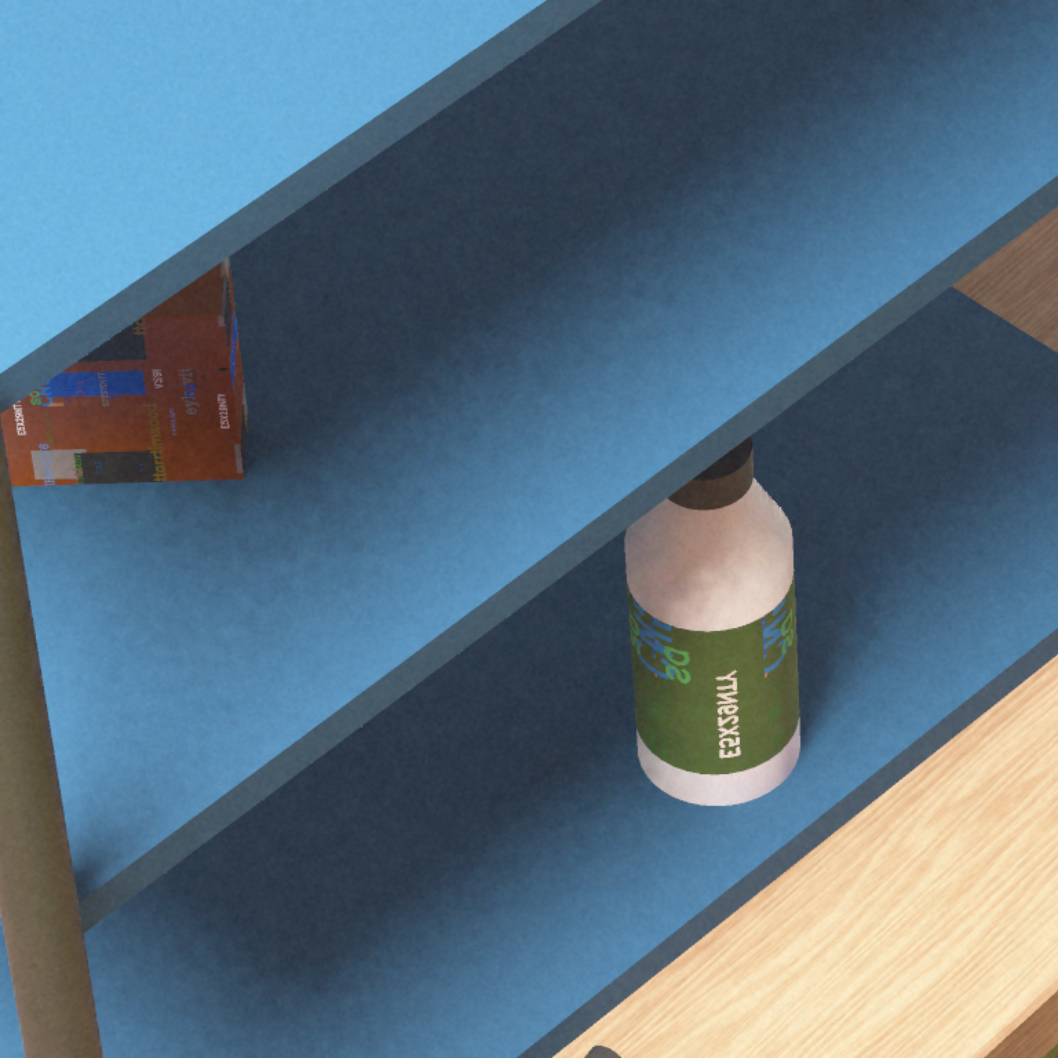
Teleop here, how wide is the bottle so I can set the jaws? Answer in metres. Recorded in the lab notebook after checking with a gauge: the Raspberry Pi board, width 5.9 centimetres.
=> 0.05 m.
